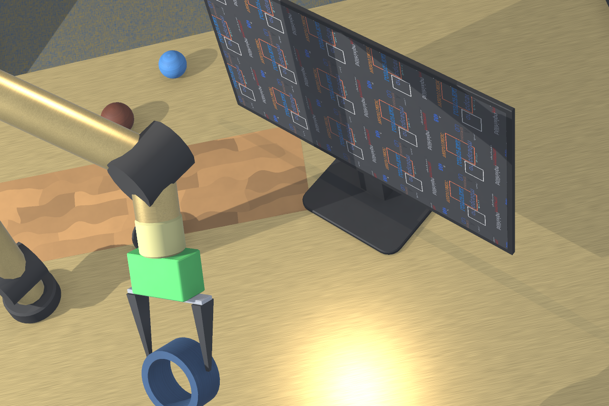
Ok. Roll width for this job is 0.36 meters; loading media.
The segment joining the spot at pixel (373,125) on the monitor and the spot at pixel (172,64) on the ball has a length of 0.6 meters.
